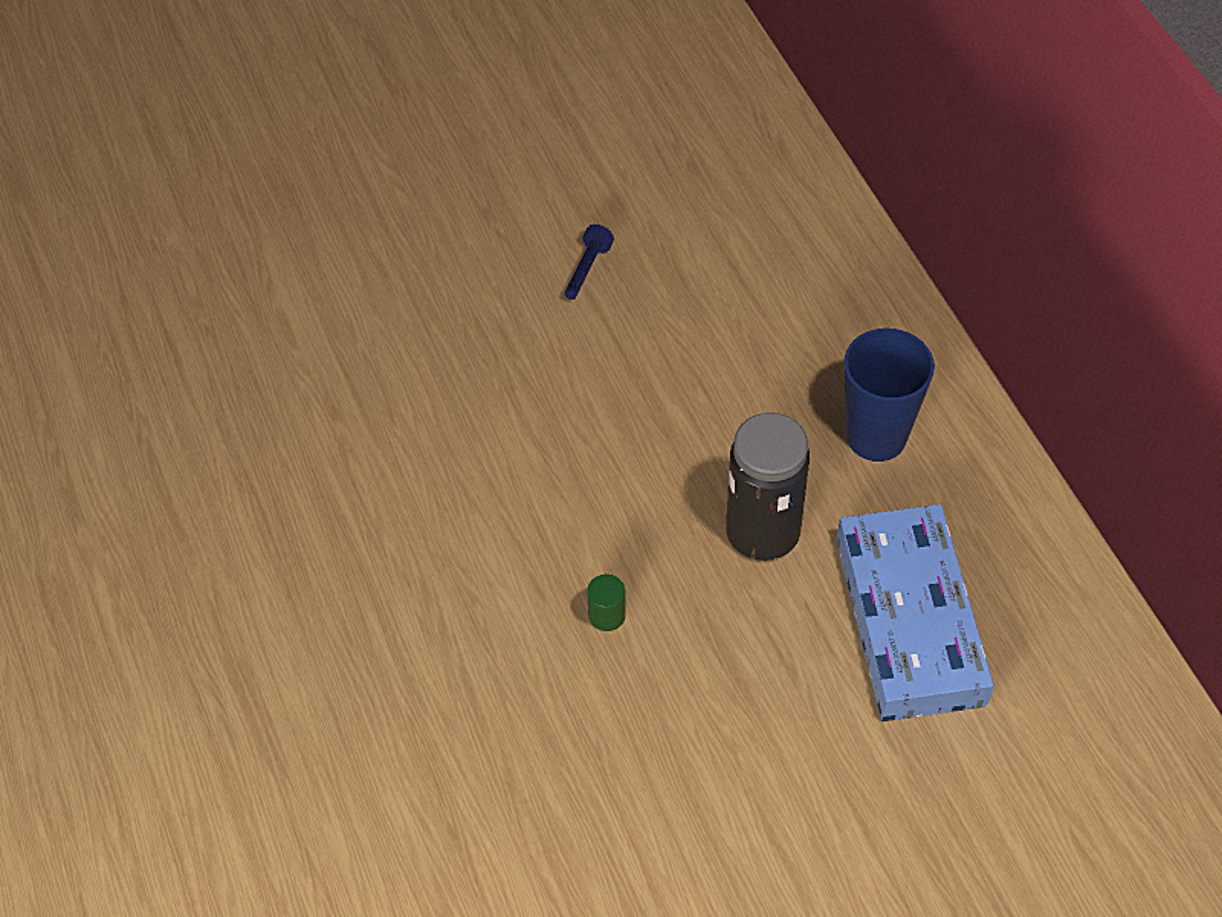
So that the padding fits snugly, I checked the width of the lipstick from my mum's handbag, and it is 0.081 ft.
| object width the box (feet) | 0.3 |
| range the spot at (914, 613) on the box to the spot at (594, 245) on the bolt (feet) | 1.6 |
